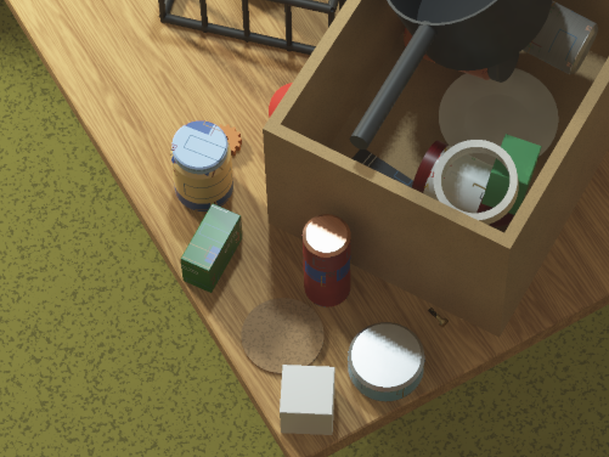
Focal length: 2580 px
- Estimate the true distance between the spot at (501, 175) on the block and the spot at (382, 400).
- 0.28 meters
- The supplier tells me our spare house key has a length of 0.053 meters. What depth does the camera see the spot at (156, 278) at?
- 4 meters
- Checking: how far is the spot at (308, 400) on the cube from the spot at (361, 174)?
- 0.26 meters
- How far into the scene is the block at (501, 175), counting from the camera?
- 2.85 meters
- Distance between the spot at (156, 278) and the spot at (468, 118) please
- 1.08 meters
